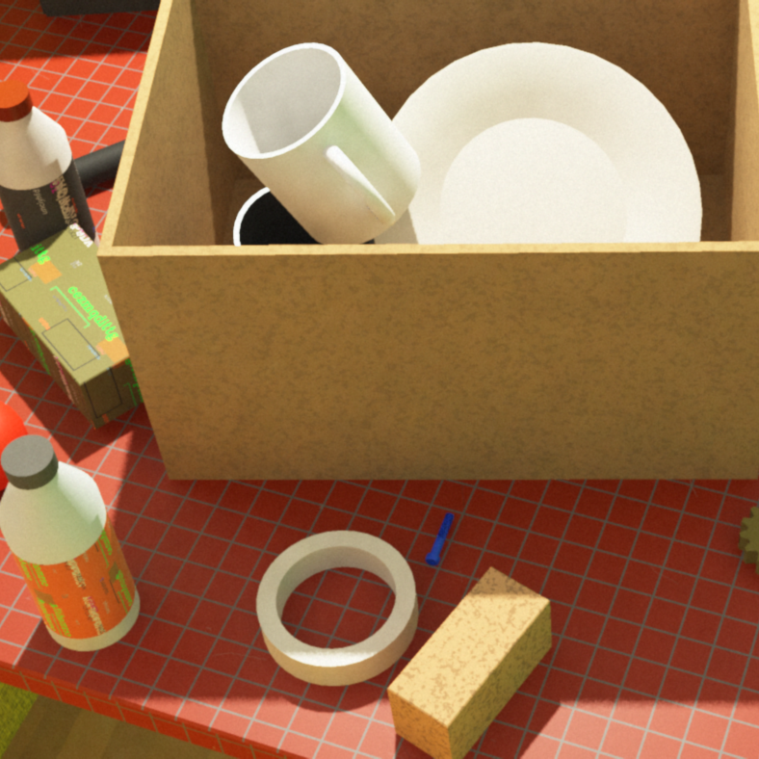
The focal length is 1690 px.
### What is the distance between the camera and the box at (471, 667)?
38.9 in

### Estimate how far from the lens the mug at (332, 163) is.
39.4 in

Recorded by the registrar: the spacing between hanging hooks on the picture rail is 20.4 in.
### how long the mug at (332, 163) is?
5.1 in

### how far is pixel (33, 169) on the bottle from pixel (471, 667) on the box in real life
19.4 in

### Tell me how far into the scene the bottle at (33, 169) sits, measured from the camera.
47.1 in

